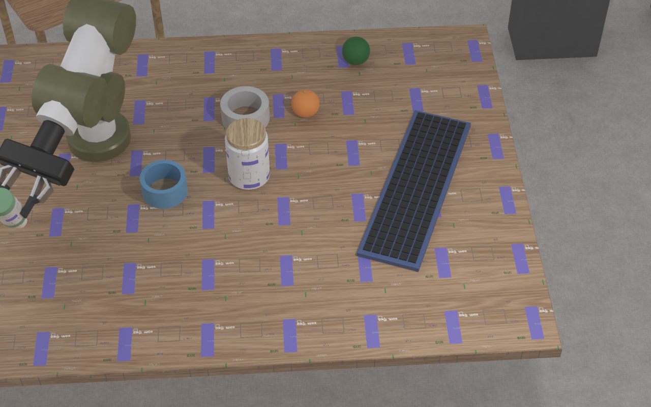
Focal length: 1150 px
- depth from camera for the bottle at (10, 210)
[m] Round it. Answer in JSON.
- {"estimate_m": 2.2}
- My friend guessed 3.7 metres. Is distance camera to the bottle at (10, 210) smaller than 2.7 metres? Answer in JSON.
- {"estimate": true}
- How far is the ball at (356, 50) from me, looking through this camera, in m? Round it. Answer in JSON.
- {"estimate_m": 2.7}
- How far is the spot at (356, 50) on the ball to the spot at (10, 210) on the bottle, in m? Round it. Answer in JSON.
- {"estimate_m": 0.9}
